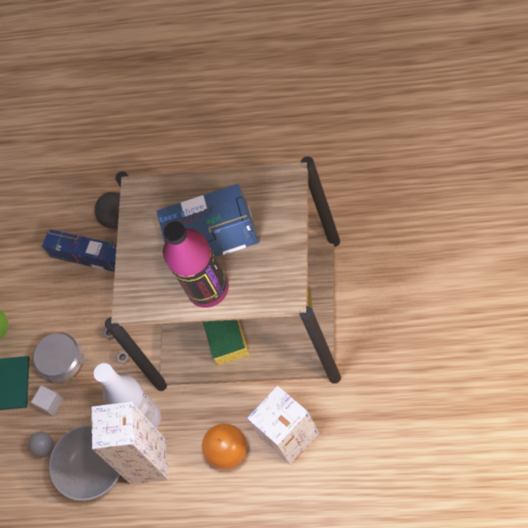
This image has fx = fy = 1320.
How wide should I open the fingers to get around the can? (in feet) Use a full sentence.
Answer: The physical width of the can comes out to 0.3 ft.
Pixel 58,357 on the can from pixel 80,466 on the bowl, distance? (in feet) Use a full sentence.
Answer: A string stretched from pixel 58,357 on the can to pixel 80,466 on the bowl would measure 0.6 ft.
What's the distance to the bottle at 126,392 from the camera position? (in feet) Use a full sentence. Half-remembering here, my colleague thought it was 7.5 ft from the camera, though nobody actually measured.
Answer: The distance from the camera to the bottle at 126,392 is 6.8 ft.
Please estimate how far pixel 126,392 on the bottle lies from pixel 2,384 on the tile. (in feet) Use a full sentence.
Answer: Taking depth into account, pixel 126,392 on the bottle and pixel 2,384 on the tile are 1.1 ft apart.
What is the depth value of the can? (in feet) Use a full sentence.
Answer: The distance between the lens and the can is 7.5 ft.
